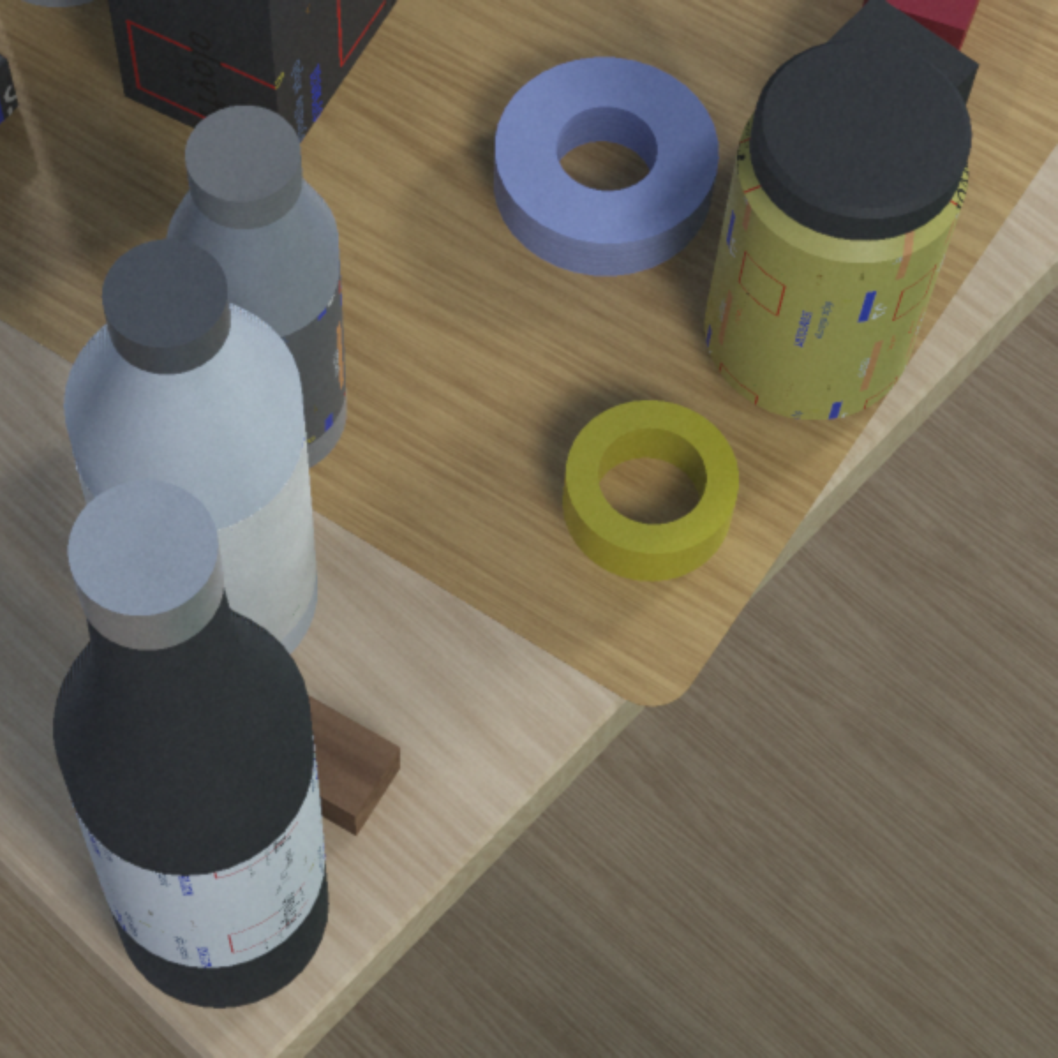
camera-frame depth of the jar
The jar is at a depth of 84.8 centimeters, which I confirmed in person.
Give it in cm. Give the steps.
Depth ~ 84.8 cm (from the question)
Answer: 84.8 cm
